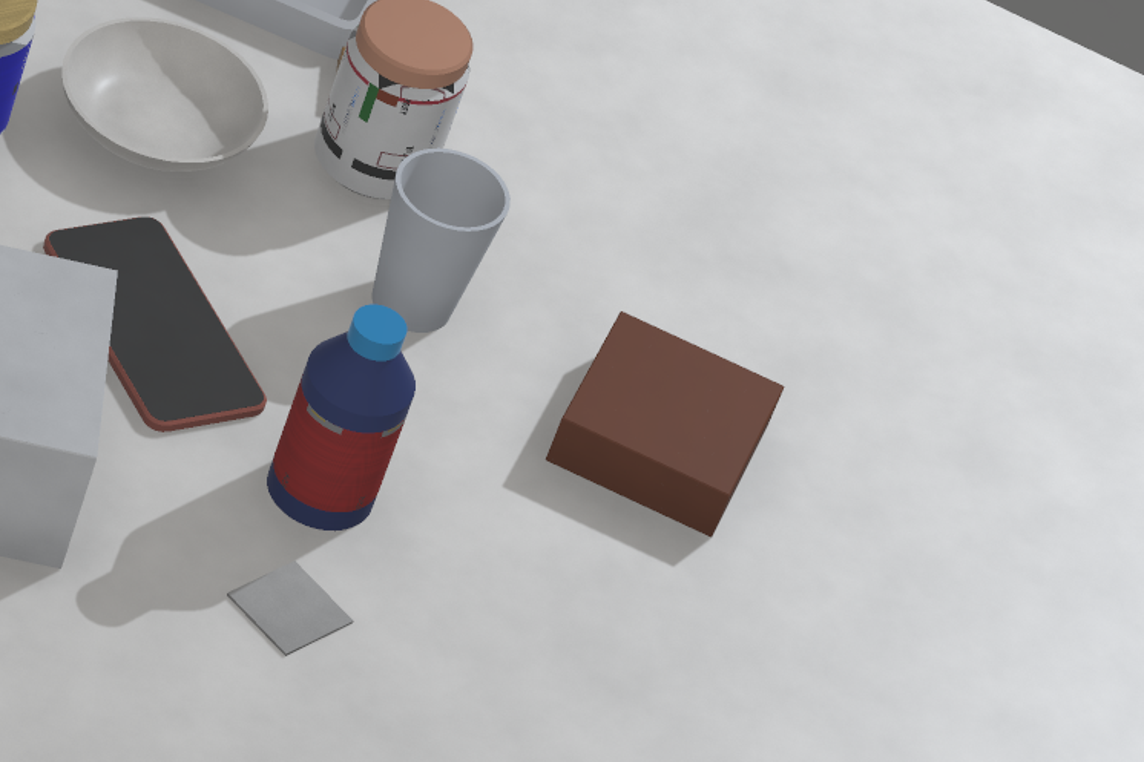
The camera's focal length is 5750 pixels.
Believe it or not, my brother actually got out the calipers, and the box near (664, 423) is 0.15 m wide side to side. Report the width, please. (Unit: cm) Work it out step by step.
True size ≈ 15.0 cm (from the question)
Answer: 15.0 cm
